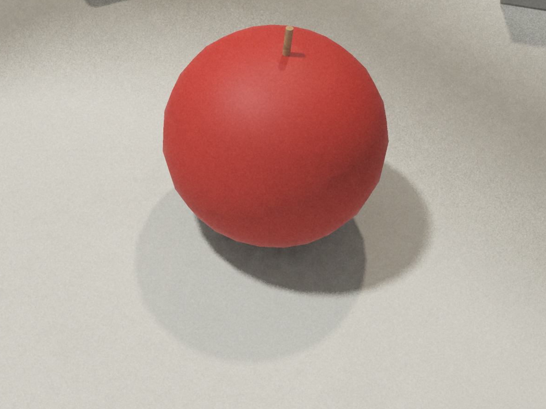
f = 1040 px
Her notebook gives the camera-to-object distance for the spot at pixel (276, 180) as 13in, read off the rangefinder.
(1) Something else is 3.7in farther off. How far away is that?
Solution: 16.7in.
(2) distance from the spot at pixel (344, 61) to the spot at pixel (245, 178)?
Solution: About 2.1in.
